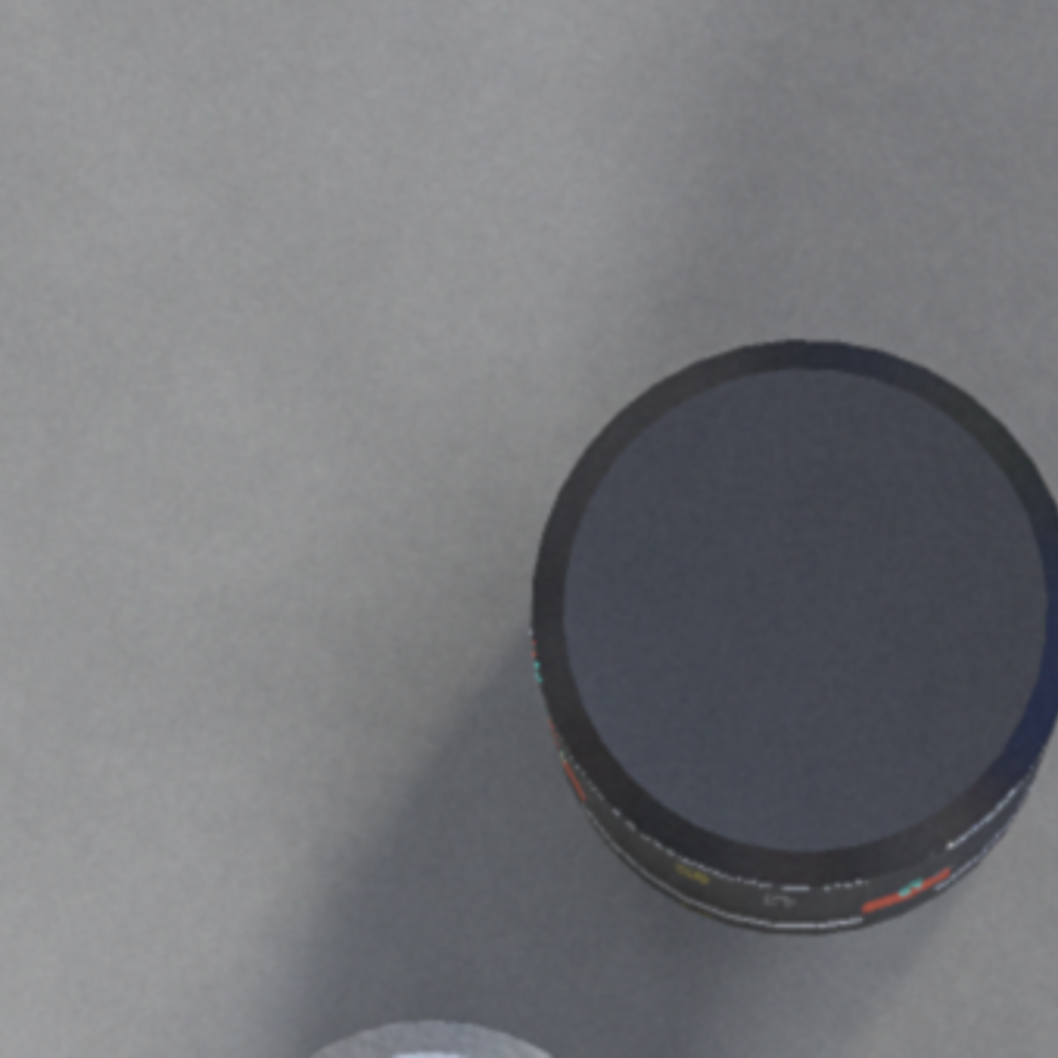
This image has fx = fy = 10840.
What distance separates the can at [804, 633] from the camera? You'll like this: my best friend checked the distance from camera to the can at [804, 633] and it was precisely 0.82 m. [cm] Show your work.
Depth ≈ 82.0 cm, as given
So the depth is 82.0 cm.
